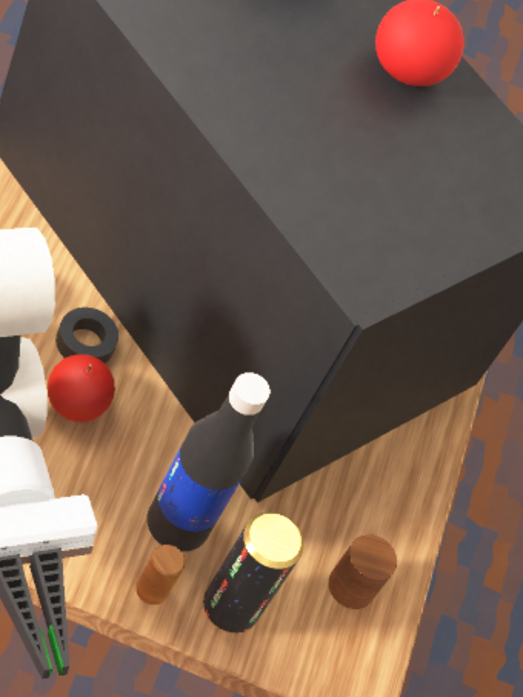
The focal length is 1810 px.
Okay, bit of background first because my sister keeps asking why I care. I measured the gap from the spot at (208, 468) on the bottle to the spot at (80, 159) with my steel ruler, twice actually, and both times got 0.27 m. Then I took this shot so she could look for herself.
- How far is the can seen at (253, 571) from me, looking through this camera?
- Approximately 1.16 m.
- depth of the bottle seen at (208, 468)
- Approximately 1.16 m.
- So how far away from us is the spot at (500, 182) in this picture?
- Approximately 1.22 m.
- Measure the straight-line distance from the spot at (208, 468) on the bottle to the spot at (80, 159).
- 0.27 m.
